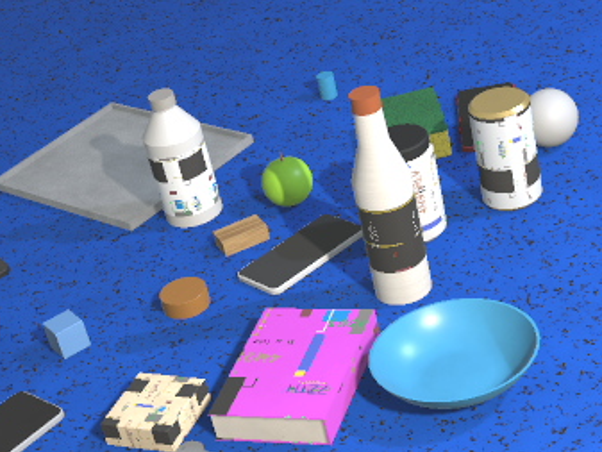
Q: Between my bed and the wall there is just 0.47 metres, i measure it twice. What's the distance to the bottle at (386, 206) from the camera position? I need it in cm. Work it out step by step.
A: True span ≈ 5.7 cm
Edge pixels: (357, 200), (413, 189)
Span in pixels = sqrt((413 - 357)^2 + (200 - 189)^2) = 57 px
Focal length ≈ 1540 px
Depth = focal length * true span / span in pixels = 1540 * 5.7 / 57 = 154.0 cm
